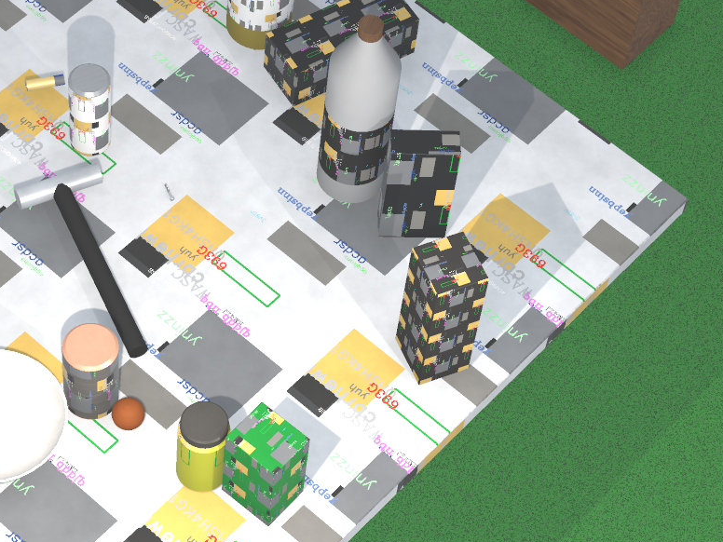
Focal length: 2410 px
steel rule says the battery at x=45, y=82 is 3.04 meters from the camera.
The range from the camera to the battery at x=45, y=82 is 3.04 meters.
